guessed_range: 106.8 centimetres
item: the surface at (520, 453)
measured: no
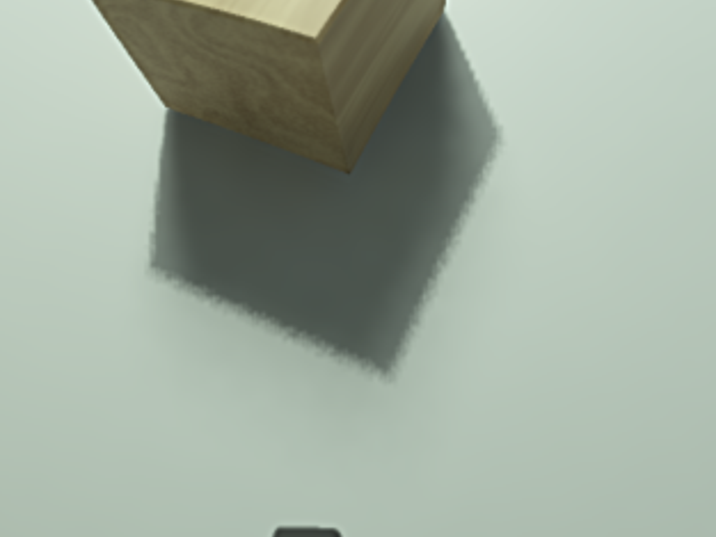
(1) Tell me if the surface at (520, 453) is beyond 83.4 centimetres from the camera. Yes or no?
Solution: No.
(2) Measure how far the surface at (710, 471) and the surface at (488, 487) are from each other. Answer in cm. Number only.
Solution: 5.8
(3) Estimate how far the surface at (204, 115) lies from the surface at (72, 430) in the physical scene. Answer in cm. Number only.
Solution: 9.1
